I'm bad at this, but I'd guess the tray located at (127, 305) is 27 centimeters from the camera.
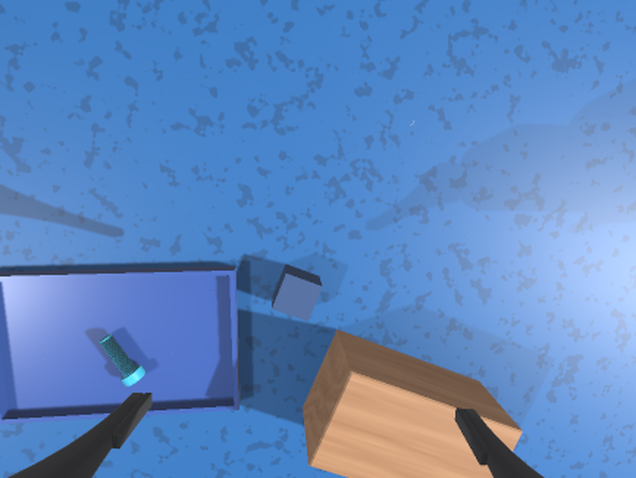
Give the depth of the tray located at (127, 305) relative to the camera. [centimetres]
Around 26.3 centimeters.
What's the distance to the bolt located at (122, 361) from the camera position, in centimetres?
26 centimeters, roughly.
